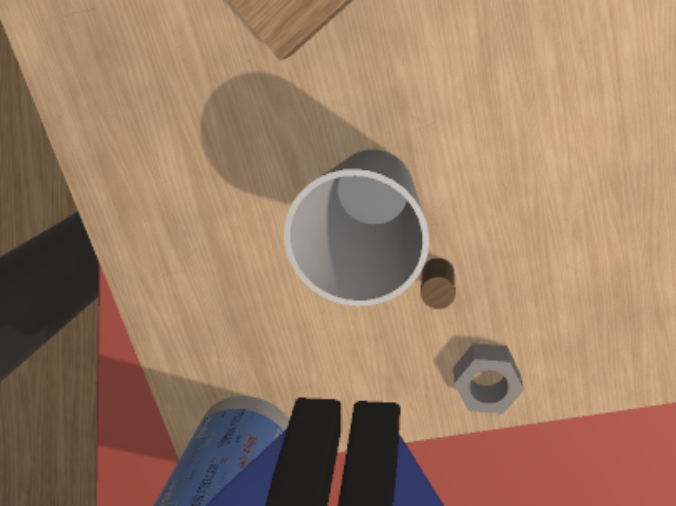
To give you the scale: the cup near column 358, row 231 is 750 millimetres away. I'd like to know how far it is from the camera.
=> 750 millimetres
